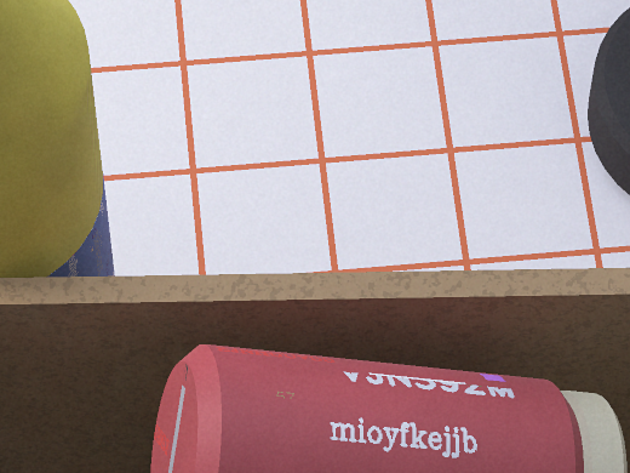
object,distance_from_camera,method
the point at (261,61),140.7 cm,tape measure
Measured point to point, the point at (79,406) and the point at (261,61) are 28.3 cm apart.
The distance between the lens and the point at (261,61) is 140.7 cm.
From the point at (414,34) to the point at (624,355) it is 31.1 cm.
